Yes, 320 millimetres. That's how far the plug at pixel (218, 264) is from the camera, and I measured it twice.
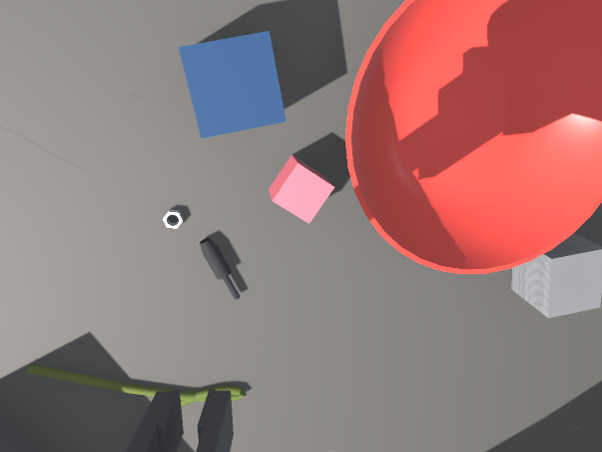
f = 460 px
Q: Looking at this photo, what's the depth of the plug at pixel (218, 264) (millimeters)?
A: 320 millimetres
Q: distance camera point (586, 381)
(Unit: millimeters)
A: 425 millimetres
